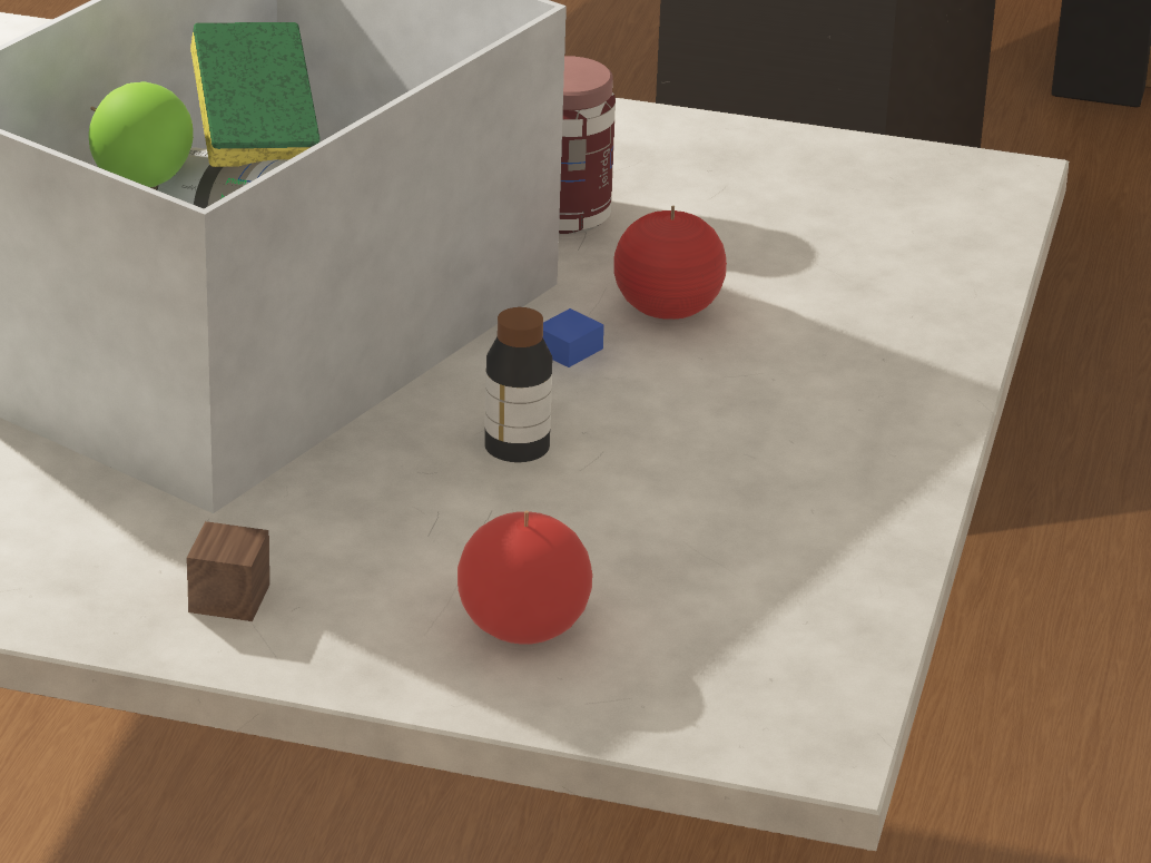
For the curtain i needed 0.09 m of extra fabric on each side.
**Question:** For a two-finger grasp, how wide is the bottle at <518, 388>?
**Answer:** 0.04 m.

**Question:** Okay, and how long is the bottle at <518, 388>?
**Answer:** 0.1 m.

